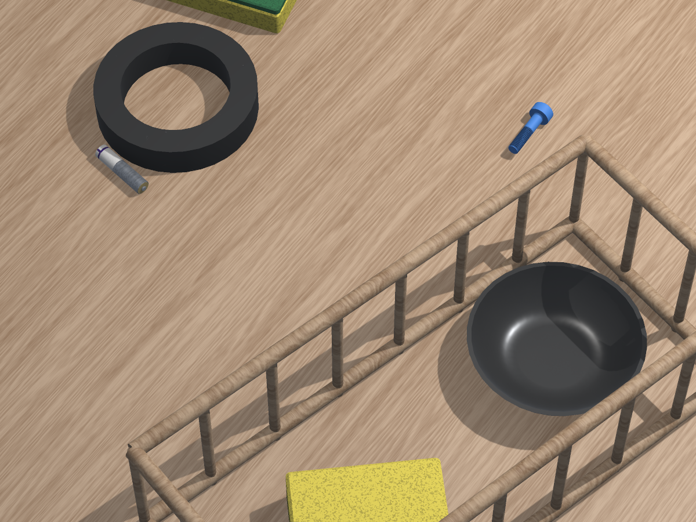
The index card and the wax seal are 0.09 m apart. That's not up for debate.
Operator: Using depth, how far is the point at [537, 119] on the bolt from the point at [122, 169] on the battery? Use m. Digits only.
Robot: 0.29
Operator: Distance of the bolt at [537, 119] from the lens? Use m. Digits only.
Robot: 1.51
